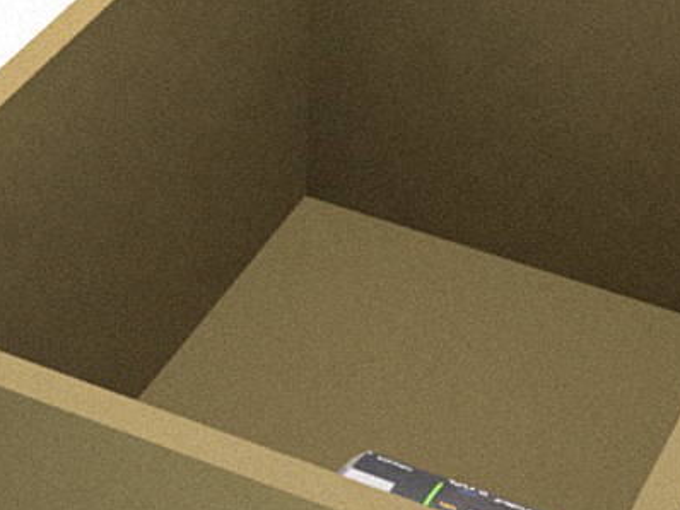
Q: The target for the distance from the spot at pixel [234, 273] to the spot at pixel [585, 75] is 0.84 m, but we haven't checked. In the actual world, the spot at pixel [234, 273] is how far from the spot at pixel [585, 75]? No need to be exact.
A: 0.2 m.
